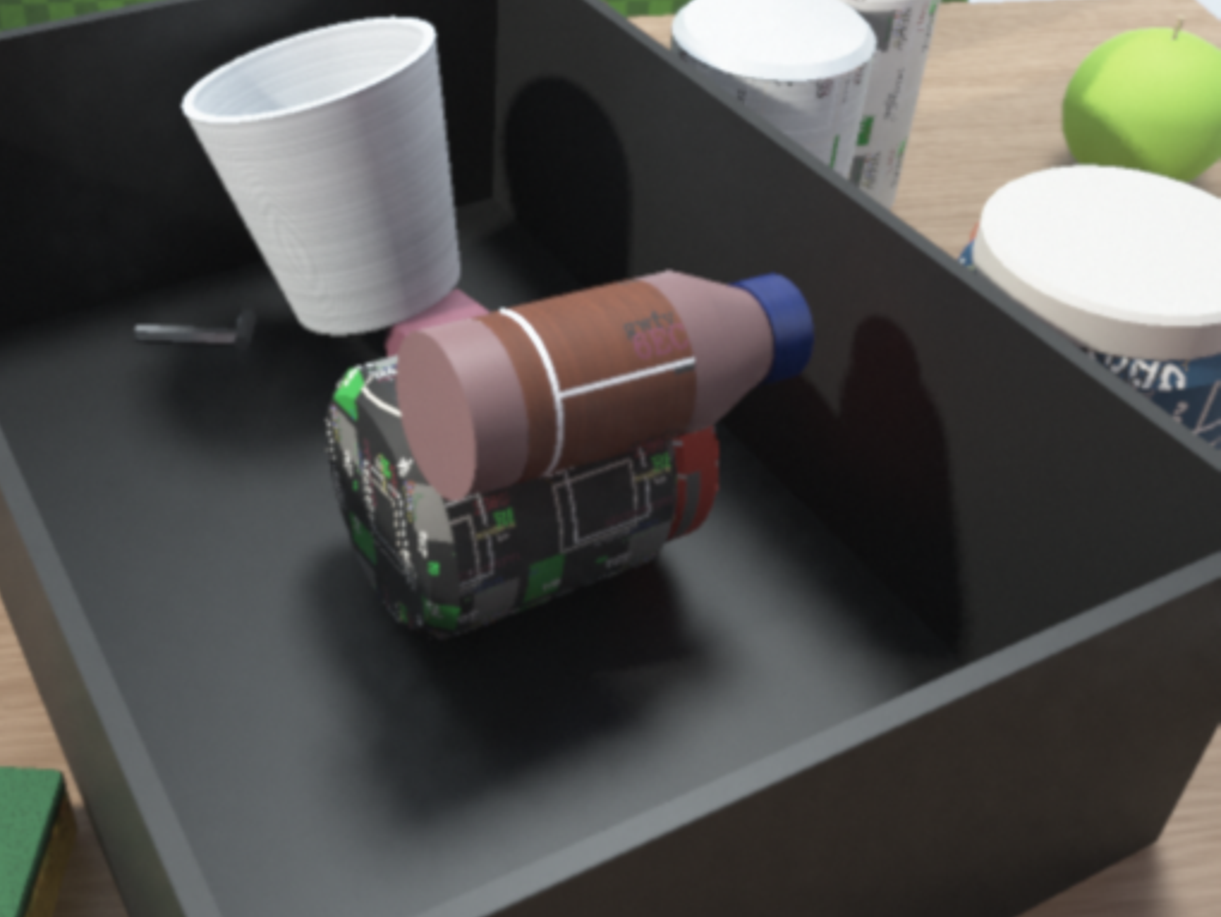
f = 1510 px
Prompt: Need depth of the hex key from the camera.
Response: Around 57.7 centimeters.

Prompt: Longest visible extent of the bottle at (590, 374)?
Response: Around 11.6 centimeters.

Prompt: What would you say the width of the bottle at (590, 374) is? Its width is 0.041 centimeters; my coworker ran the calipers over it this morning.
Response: I think there's been a mix-up: it looks like 4.3 centimeters, not 0.041 centimeters.

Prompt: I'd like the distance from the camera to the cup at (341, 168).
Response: Around 49.5 centimeters.

